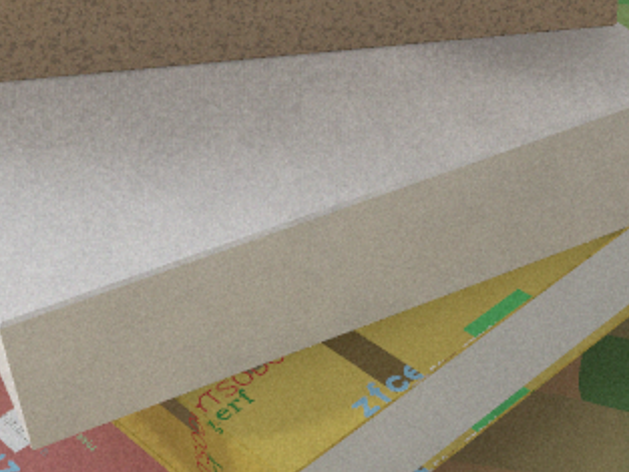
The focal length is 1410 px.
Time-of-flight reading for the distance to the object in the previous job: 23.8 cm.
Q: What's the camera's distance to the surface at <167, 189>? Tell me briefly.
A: The depth at the surface at <167, 189> is 27.8 cm.
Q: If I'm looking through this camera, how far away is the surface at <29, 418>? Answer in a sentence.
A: The z-distance from the camera to the surface at <29, 418> is 26.4 cm.
